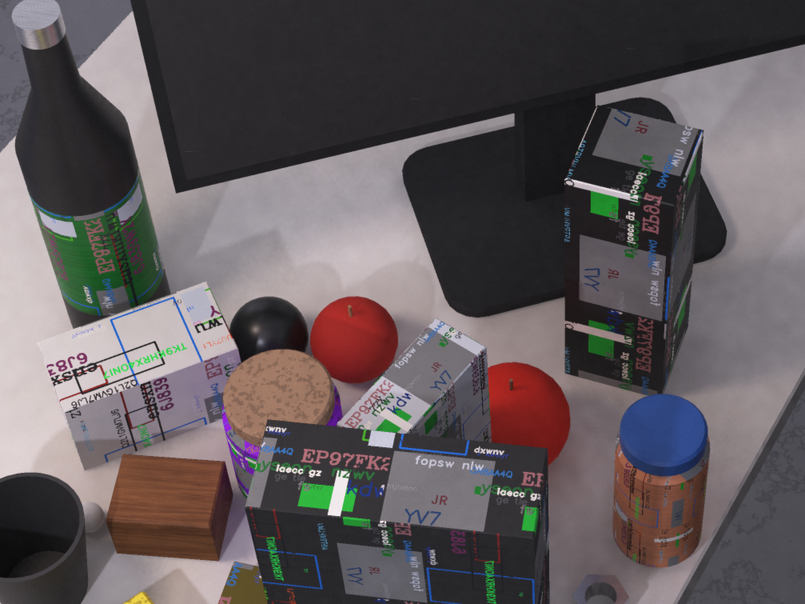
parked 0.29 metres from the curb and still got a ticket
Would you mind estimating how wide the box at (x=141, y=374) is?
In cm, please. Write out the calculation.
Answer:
Depth ≈ 134.9 cm
Opposite edges: (60, 406), (234, 341)
Size in pixels = √((234 − 60)² + (406 − 341)²) = 186 px
Focal length ≈ 1990 px
Physical size = depth × size in pixels ÷ focal length = 134.9 × 186 ÷ 1990 = 12.6 cm
